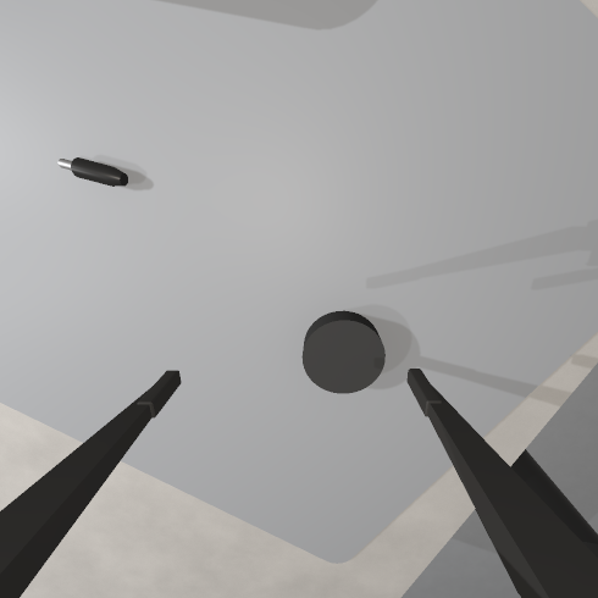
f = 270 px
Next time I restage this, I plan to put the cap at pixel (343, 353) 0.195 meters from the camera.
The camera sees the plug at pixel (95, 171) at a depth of 0.166 meters.
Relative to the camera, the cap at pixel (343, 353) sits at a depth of 0.186 meters.
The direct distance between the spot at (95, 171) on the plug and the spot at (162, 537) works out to 0.333 meters.
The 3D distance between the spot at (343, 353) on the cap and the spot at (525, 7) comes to 0.217 meters.
